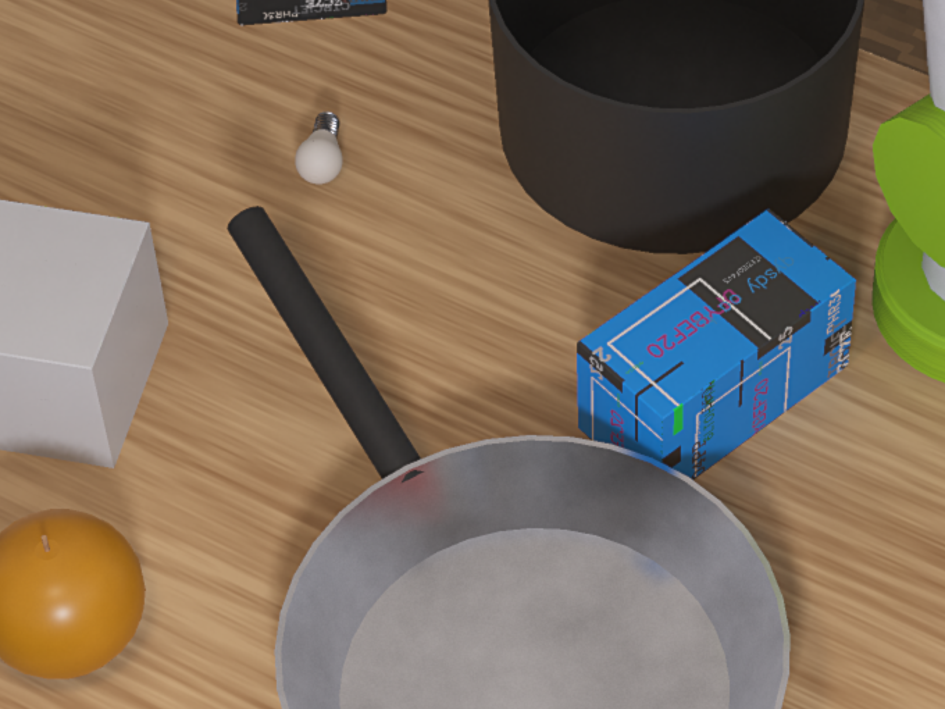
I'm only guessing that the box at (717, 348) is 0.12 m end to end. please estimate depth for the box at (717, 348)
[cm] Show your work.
Physical span ≈ 15.0 cm
Edges: (595, 440), (835, 262)
Apparent span = √((835 − 595)² + (440 − 262)²) = 299 px
Focal length ≈ 2990 px
Distance = focal length × physical span / apparent span = 2990 × 15.0 / 299 = 150.0 cm
